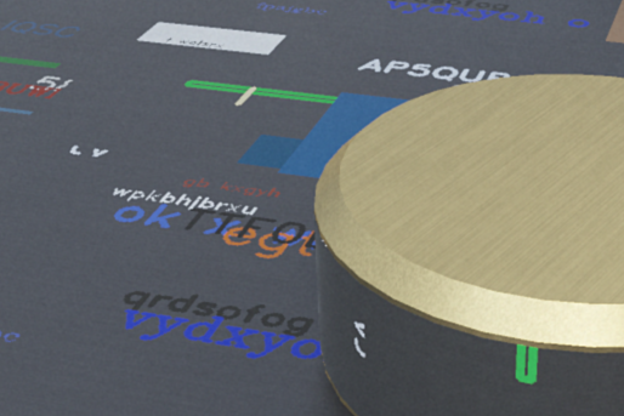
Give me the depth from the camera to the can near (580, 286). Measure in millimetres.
179
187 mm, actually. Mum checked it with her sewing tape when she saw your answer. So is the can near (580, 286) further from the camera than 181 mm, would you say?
Yes.
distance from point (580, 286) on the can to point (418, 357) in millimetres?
26
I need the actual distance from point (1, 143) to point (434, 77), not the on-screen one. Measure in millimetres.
109
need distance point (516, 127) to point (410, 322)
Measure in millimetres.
54
